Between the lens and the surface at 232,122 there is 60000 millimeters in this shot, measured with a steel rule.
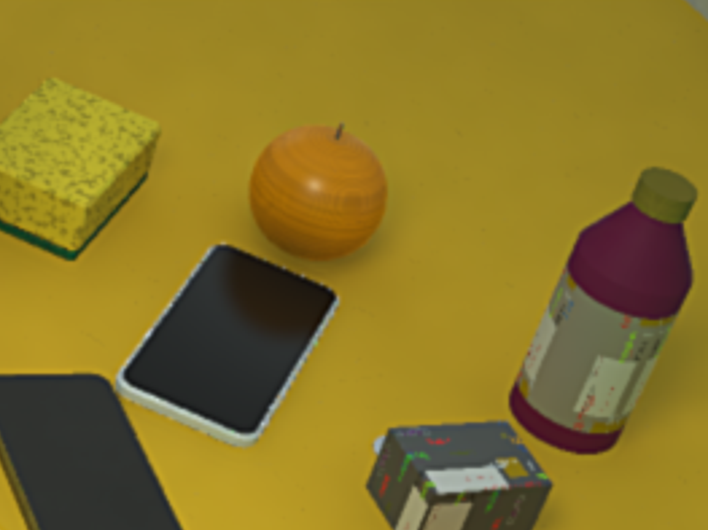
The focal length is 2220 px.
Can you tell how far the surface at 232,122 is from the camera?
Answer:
60000 millimeters can't be right. It looks like about 1346 millimeters.
